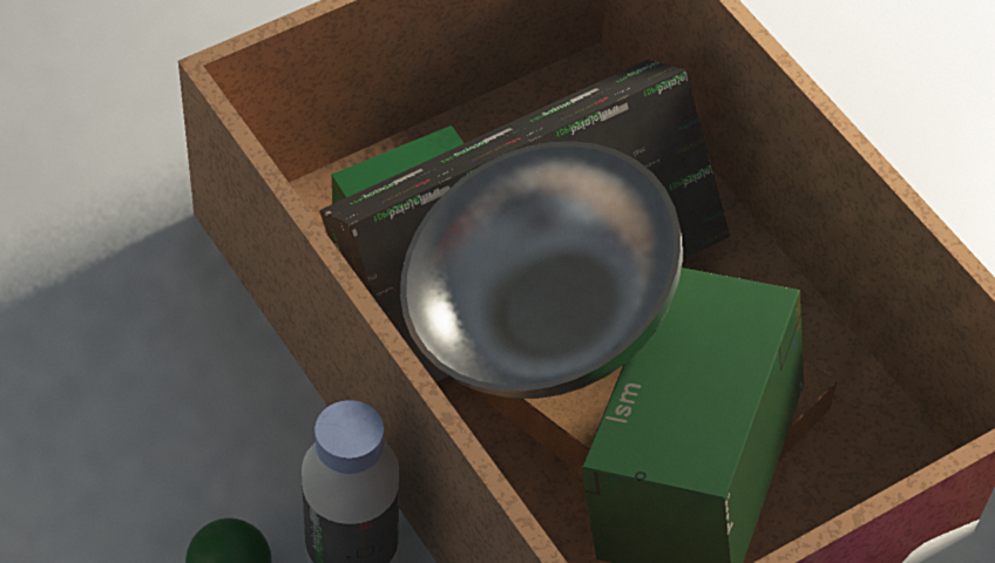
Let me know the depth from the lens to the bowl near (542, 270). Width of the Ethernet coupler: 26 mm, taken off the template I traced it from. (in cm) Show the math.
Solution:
Actual size ≈ 13.3 cm
Edge pixels: (412, 336), (674, 205)
Size in pixels = √((674 − 412)² + (336 − 205)²) = 293 px
Focal length ≈ 2400 px
Distance = focal length × actual size / size in pixels = 2400 × 13.3 / 293 = 108.9 cm
